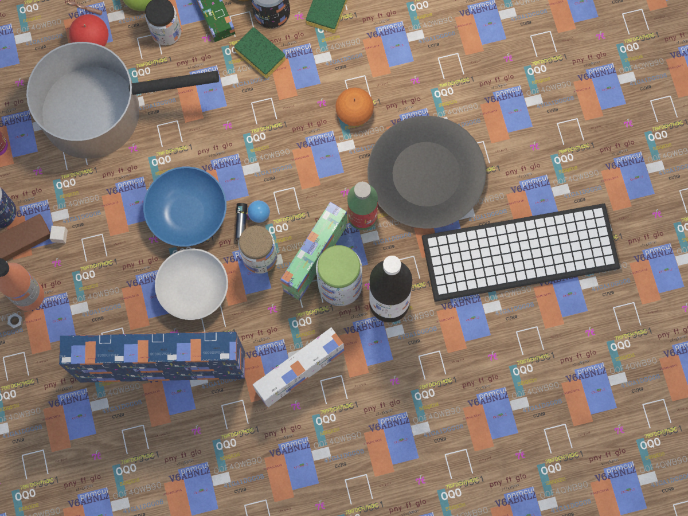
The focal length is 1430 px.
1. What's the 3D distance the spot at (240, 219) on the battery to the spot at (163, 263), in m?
0.17m
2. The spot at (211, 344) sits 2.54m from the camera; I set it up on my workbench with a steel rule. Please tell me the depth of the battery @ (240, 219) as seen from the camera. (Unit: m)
2.78m
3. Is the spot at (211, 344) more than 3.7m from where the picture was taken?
nope
